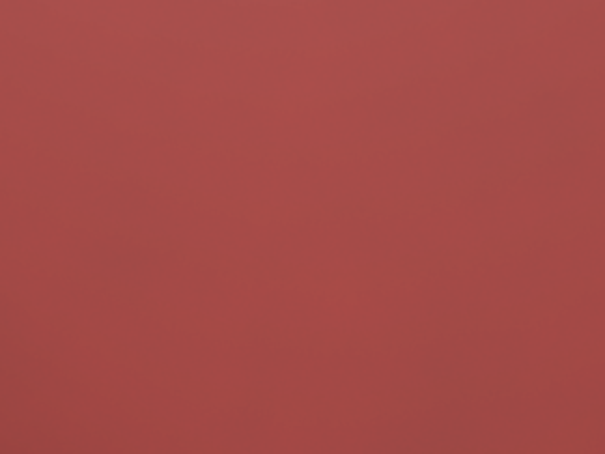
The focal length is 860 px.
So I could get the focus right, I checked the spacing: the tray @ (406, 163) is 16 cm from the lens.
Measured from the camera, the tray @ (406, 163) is 16 cm away.
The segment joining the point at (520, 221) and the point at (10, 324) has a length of 10.2 cm.
